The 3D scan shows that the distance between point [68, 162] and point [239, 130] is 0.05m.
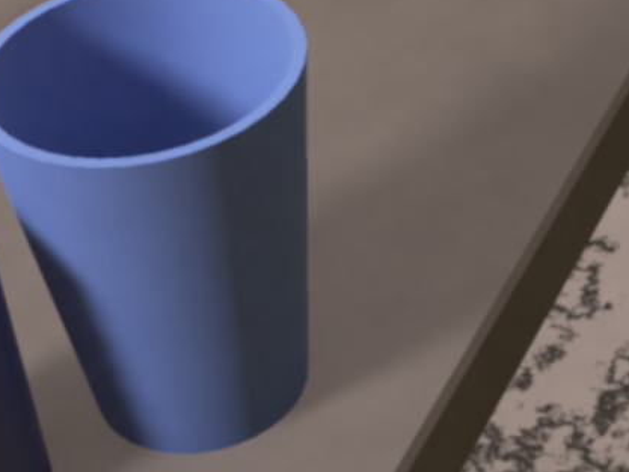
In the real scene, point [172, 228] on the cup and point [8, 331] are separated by 0.07m, point to point.
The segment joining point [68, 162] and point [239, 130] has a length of 0.05m.
